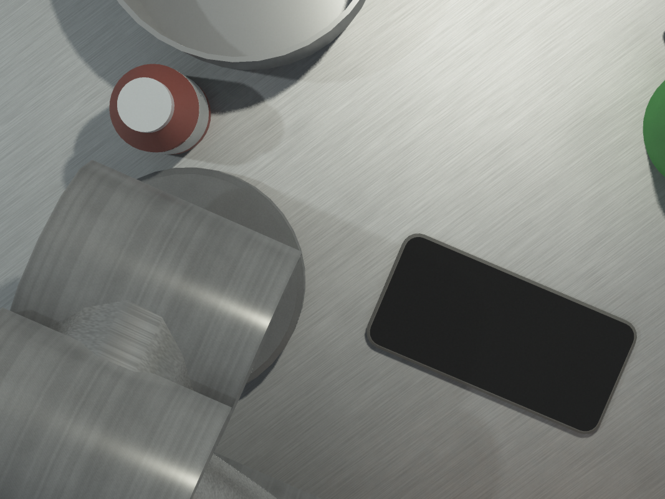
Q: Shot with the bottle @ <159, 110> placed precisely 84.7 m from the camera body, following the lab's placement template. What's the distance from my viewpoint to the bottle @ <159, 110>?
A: I think there's been a mix-up: it looks like 84.7 cm, not 84.7 m.
